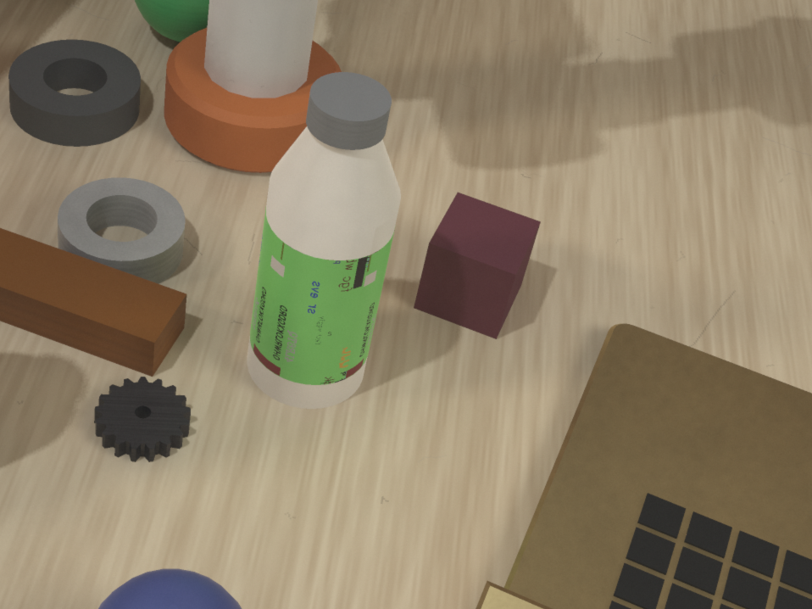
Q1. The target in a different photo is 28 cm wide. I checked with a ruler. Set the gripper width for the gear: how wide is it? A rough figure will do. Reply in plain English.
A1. 4 cm

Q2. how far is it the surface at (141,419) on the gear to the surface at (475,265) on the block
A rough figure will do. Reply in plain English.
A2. Just about 16 cm.

